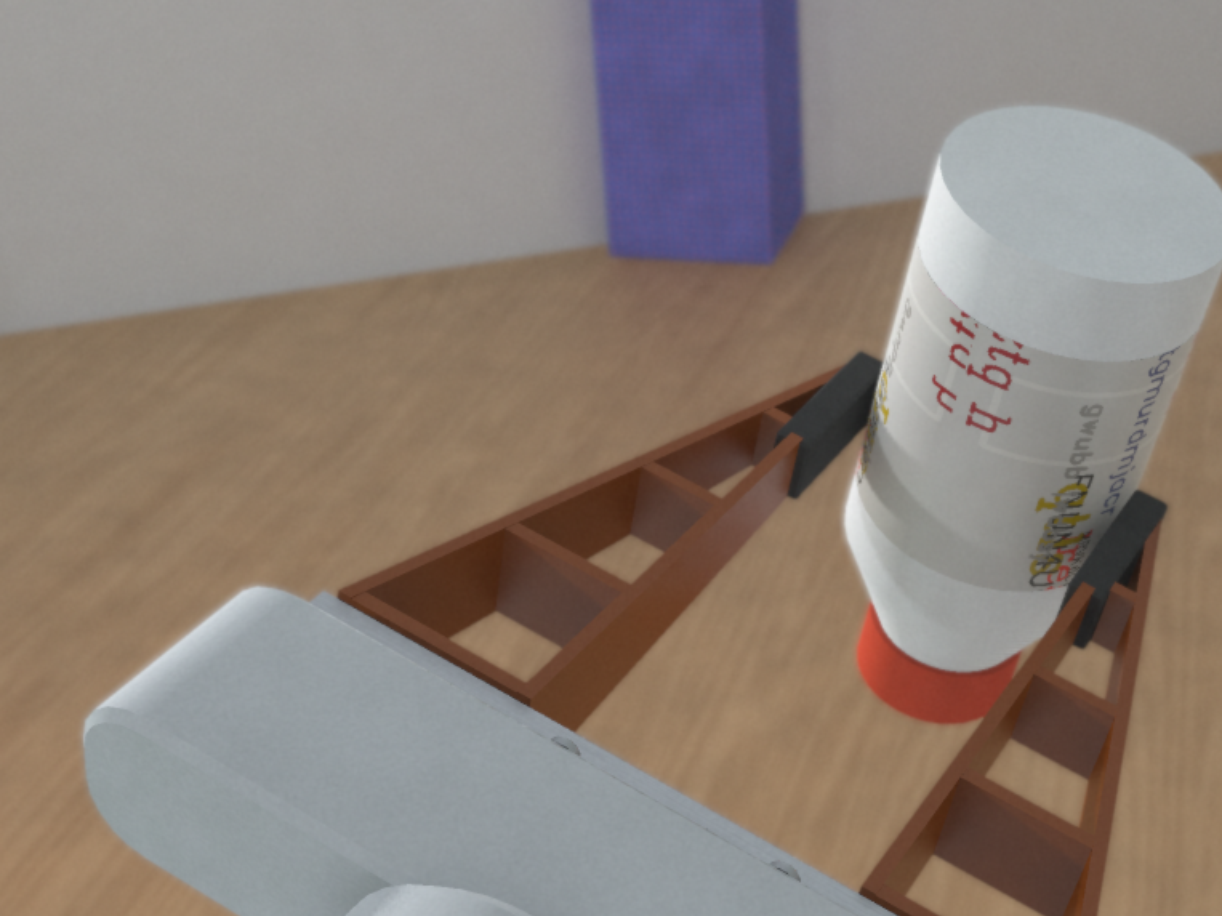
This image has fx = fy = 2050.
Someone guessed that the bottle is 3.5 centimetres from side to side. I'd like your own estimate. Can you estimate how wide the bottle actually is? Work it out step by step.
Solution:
Distance ~ 33.5 cm
Edge pixels: (883, 368), (1143, 468)
Span in the image = sqrt((1143 - 883)**2 + (468 - 368)**2) = 279 px
Physical span = distance * span in the image / focal length = 33.5 * 279 / 2050 = 4.6 cm
